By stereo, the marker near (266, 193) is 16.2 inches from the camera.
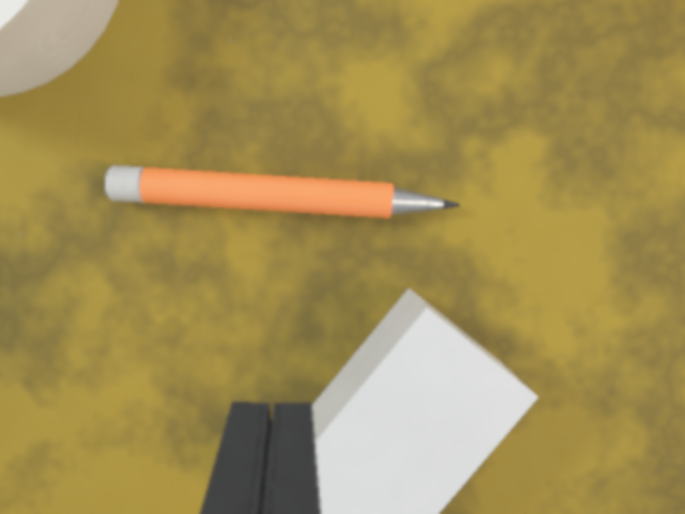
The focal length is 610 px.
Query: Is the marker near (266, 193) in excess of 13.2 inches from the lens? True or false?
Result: true
